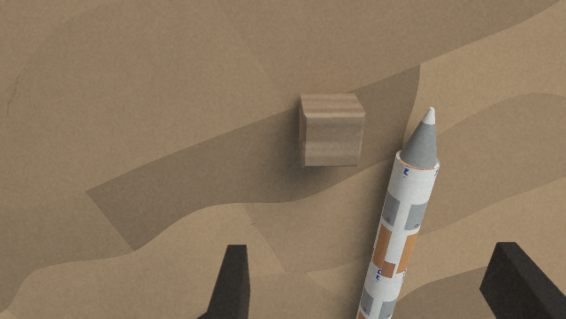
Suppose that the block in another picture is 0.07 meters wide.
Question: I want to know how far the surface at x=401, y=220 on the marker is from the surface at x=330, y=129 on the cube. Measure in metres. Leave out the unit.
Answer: 0.054

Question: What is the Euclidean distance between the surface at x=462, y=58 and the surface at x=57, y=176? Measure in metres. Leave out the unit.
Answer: 0.165

